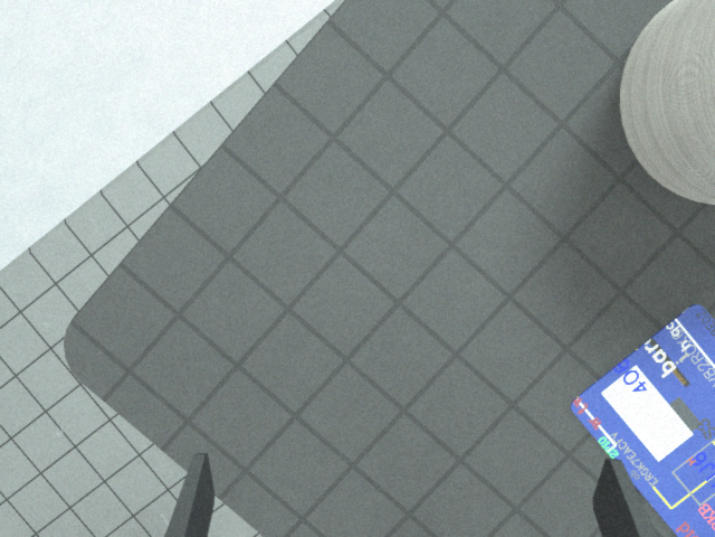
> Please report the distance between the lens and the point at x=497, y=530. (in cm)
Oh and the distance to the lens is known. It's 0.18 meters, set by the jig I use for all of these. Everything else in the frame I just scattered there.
18 cm.
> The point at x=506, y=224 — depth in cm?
About 17.1 cm.
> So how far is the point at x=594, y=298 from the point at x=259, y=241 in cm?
About 8.9 cm.
